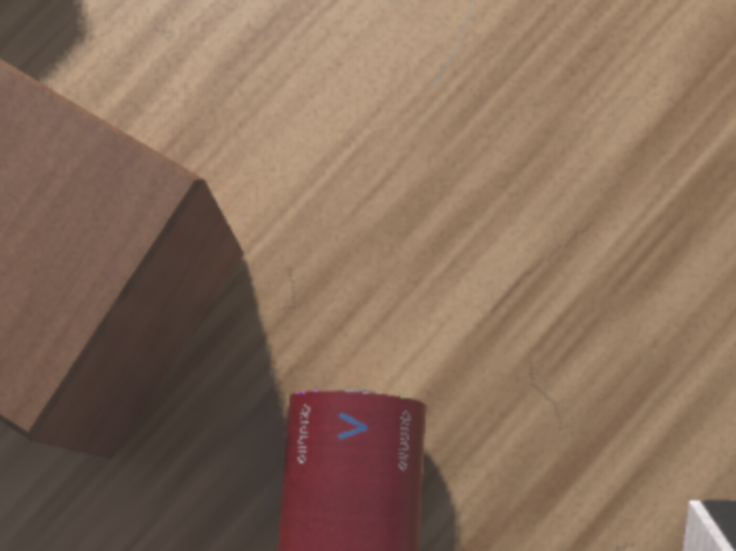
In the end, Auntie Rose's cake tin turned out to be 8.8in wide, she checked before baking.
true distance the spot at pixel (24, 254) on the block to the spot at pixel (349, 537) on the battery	2.8in.
